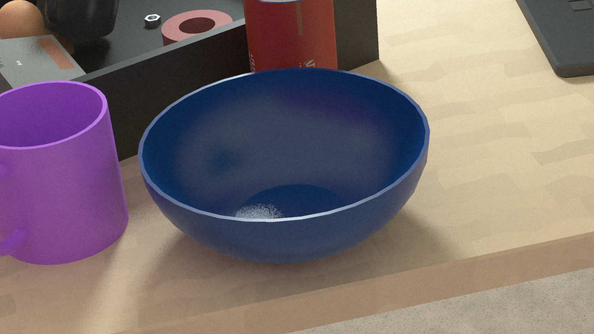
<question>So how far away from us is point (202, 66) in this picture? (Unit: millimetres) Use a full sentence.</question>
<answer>In camera coordinates, point (202, 66) has a depth of 940mm.</answer>
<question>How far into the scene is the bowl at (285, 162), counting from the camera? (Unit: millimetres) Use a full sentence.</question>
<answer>Along the camera's viewing axis, the bowl at (285, 162) is 895mm out.</answer>
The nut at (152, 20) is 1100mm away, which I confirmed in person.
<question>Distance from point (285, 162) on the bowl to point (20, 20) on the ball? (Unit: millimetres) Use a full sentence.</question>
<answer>Point (20, 20) on the ball and point (285, 162) on the bowl are 274mm apart.</answer>
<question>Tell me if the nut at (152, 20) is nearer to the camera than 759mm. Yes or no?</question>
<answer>no</answer>
